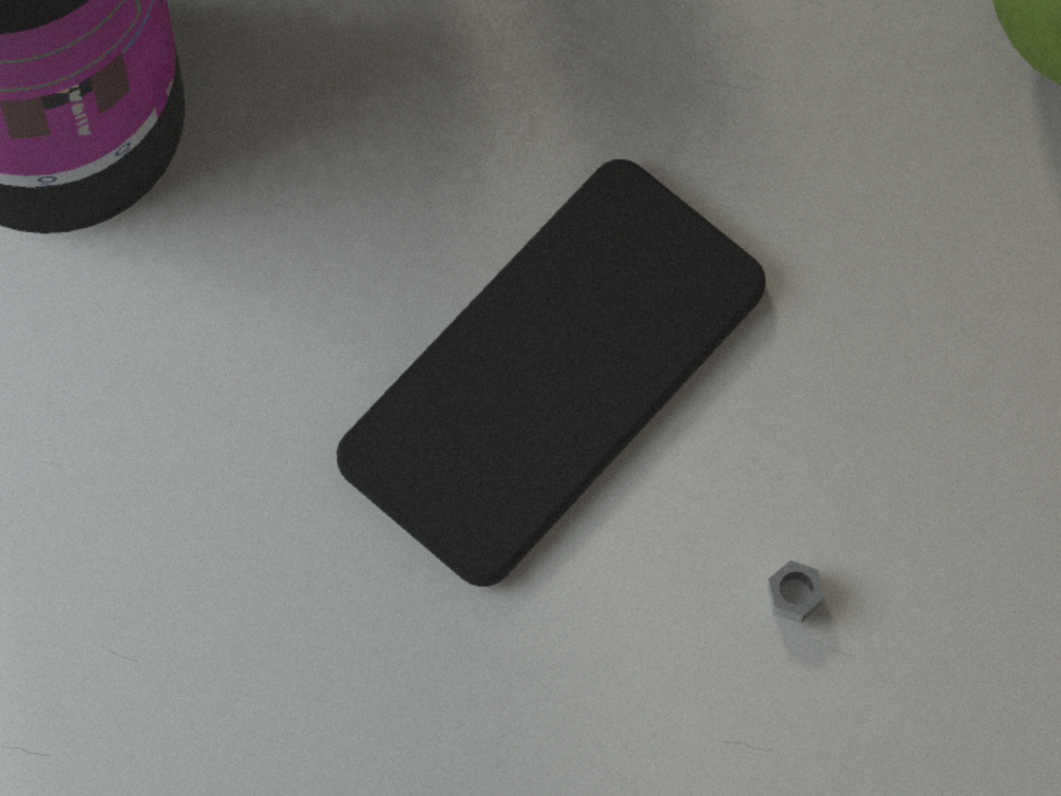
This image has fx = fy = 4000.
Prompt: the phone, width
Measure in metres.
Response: 0.07 meters

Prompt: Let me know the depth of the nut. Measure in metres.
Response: 1.26 meters

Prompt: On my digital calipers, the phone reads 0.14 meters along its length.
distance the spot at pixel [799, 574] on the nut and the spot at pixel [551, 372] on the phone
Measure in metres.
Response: 0.1 meters

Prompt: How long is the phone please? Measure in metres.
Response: 0.14 meters

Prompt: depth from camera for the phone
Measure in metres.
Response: 1.26 meters

